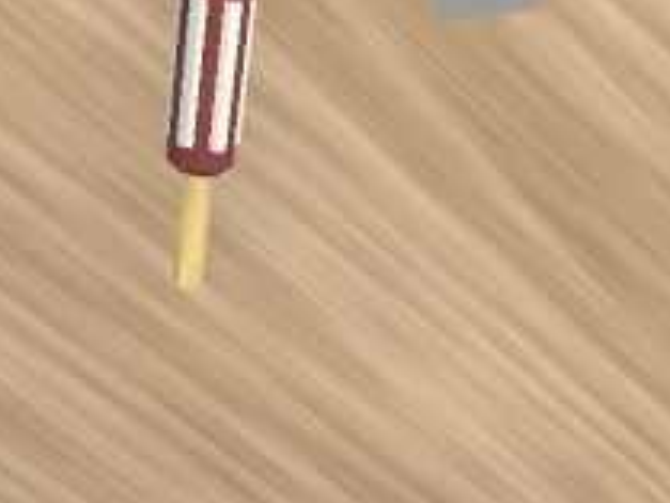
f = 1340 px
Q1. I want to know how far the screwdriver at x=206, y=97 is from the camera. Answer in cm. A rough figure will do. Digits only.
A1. 40

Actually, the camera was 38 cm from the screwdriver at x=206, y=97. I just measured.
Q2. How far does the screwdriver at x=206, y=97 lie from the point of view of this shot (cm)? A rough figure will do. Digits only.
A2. 38

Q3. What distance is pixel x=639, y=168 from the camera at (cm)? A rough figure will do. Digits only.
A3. 40

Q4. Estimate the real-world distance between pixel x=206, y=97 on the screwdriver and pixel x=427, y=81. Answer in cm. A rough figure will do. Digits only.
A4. 6

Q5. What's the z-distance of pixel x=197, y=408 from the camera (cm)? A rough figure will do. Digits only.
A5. 44

